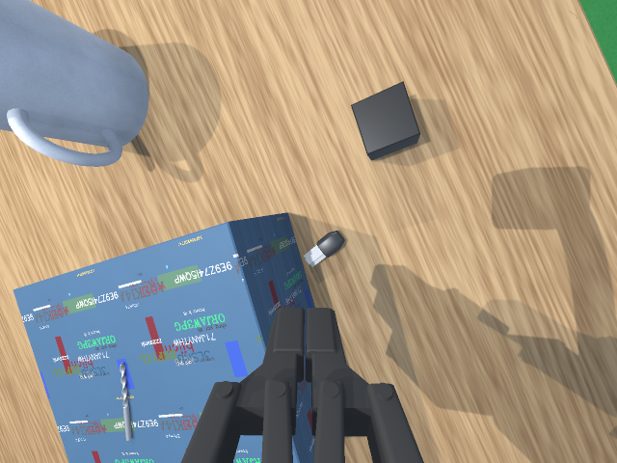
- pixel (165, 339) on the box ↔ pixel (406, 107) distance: 0.201 meters
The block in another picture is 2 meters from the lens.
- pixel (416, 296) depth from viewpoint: 0.217 meters
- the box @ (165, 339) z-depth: 0.175 meters
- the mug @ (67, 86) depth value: 0.203 meters
